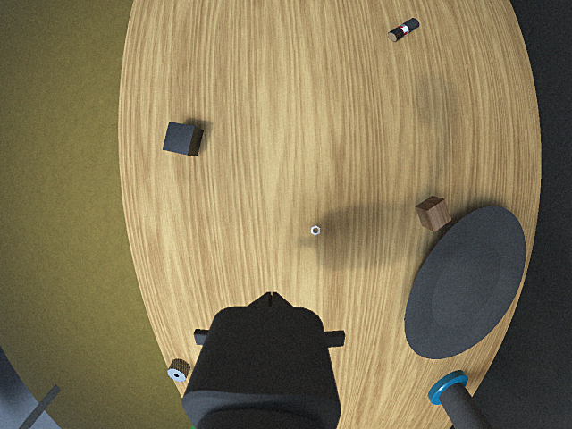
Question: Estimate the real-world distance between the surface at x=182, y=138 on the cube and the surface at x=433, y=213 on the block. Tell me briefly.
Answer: It comes to 0.273 m.

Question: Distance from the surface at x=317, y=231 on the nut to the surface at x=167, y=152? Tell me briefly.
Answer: Just about 0.19 m.

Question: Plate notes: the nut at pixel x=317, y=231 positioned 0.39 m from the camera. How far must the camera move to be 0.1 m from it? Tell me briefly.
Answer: Going by the figure you gave, it's 0.29 m.

